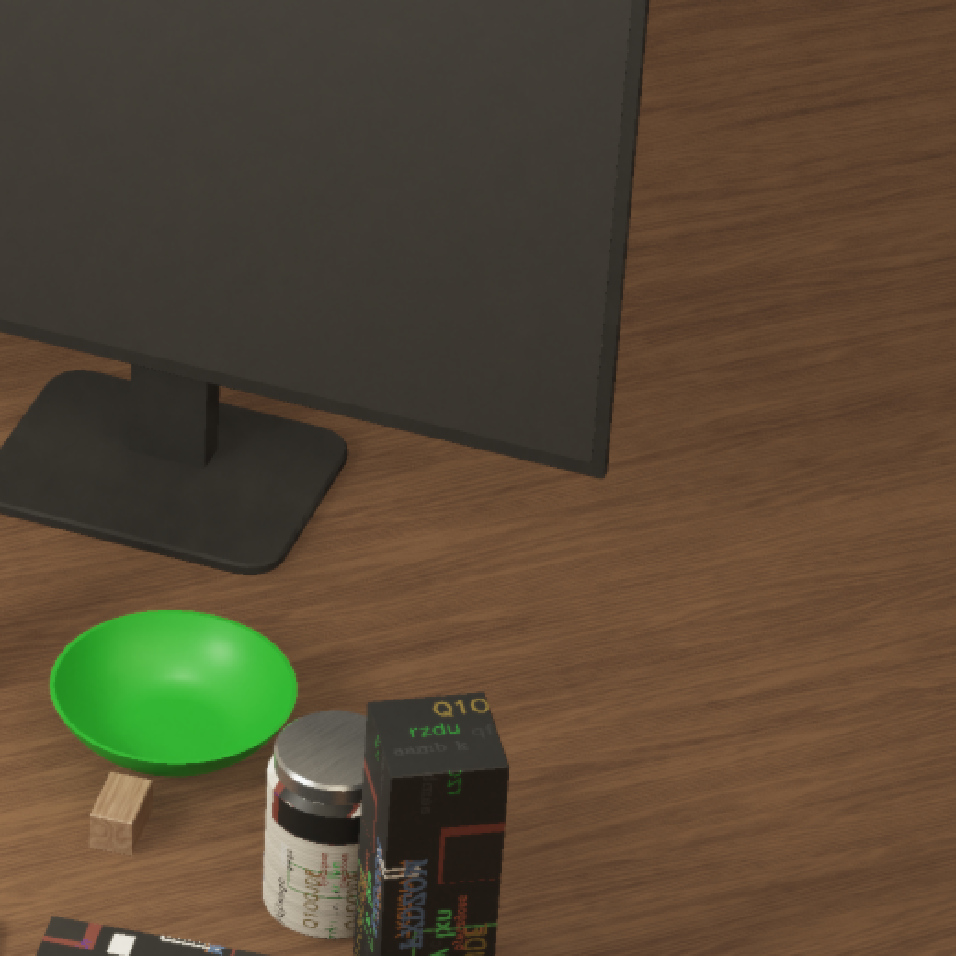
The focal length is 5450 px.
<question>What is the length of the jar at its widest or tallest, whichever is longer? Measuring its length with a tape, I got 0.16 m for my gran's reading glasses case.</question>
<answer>0.14 m.</answer>
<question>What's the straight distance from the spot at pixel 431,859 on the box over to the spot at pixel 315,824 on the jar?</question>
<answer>0.1 m.</answer>
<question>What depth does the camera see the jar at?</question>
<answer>3.26 m.</answer>
